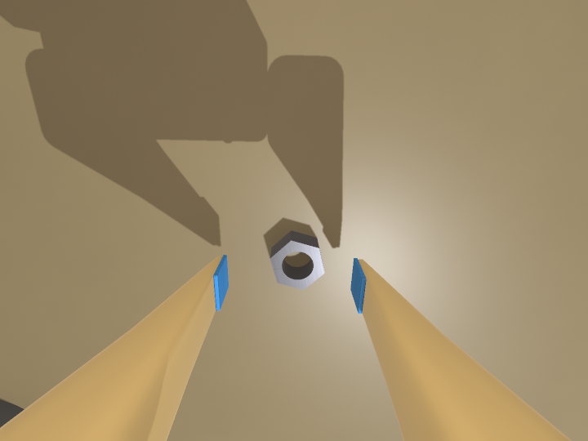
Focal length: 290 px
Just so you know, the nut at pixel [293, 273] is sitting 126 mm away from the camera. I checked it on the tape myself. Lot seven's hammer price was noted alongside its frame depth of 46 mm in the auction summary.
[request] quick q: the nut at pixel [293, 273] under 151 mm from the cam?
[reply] Yes
